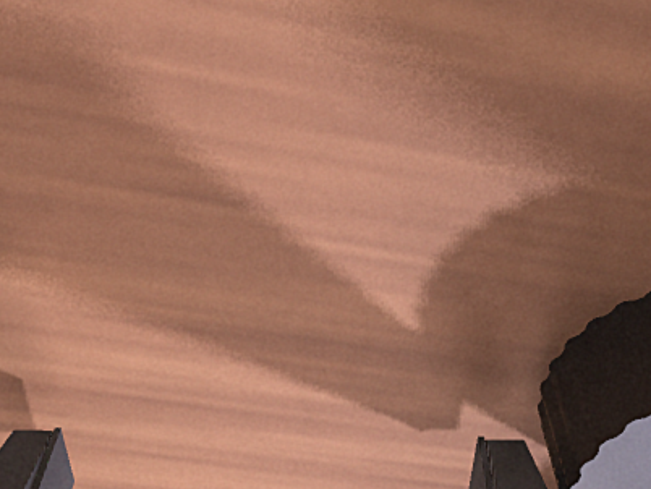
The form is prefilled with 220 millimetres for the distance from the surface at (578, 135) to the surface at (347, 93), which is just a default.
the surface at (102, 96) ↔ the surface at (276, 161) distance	24 millimetres.
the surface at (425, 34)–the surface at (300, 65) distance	16 millimetres.
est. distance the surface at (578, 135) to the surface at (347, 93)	32 millimetres.
